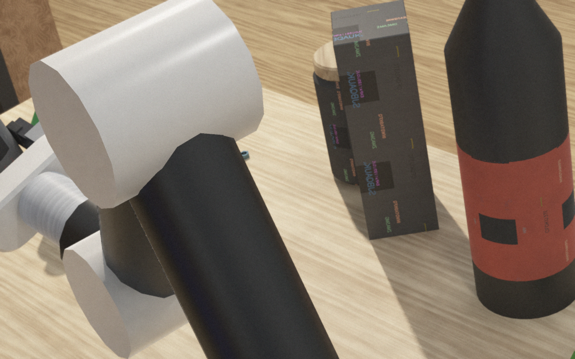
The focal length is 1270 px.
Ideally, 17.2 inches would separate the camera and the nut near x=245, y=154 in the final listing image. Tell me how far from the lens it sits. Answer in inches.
52.5 inches
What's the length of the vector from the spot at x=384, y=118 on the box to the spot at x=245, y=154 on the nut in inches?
10.5 inches
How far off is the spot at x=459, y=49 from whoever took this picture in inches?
36.7 inches
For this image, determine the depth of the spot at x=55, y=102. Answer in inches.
27.1 inches
